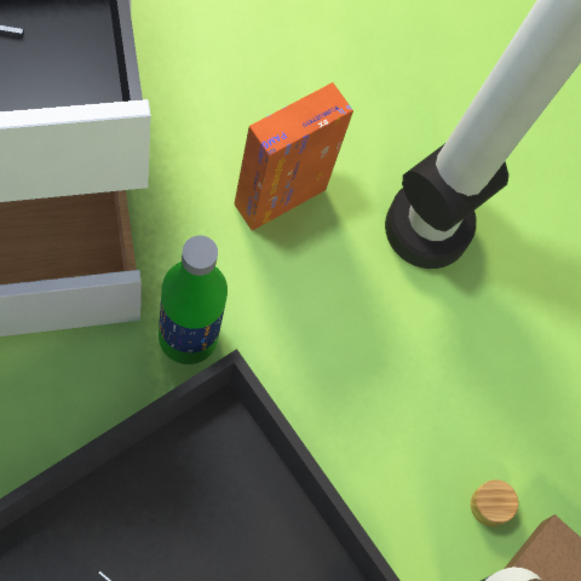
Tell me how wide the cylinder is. Somewhere near 0.047 metres.
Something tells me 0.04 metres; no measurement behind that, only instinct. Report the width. My estimate is 0.047 metres.
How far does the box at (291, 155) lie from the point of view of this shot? That's 1.194 metres.
